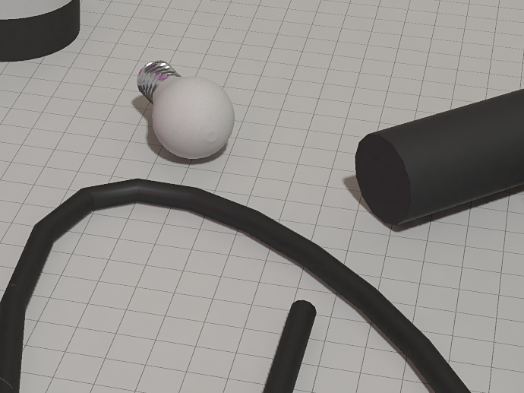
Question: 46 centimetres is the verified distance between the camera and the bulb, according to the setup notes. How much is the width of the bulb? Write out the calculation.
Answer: Depth ≈ 46.0 cm (from the question)
Edge pixels: (166, 148), (195, 76)
Size in the image = √((195 - 166)² + (148 - 76)²) = 78 px
Focal length ≈ 1620 px
Real size = depth · size in the image / focal length = 46.0 · 78 / 1620 = 2.2 cm
